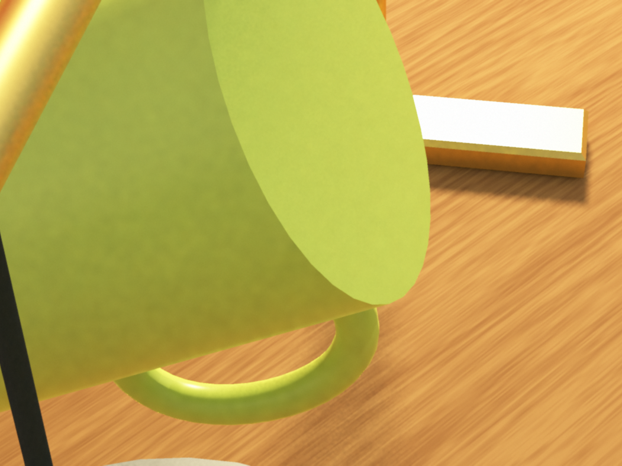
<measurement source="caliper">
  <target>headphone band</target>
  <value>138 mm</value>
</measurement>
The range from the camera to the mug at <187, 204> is 247 mm.
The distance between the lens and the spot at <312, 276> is 253 mm.
